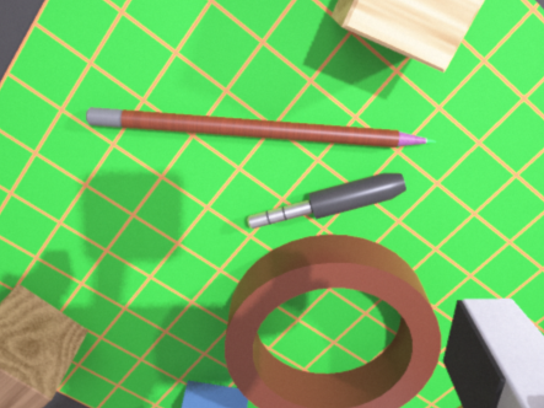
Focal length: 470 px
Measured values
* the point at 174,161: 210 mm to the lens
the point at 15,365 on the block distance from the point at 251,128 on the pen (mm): 146
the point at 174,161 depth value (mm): 210
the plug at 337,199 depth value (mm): 204
